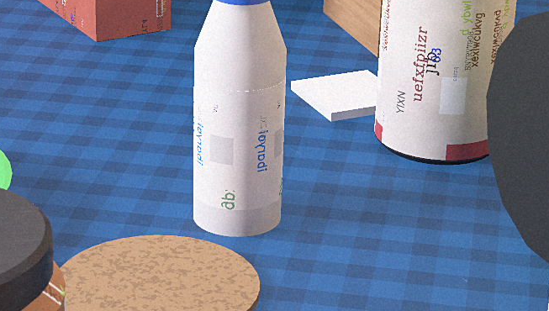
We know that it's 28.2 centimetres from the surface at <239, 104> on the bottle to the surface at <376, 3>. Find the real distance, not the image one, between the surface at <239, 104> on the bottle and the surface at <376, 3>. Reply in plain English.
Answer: The stated value is 28.2 centimetres.
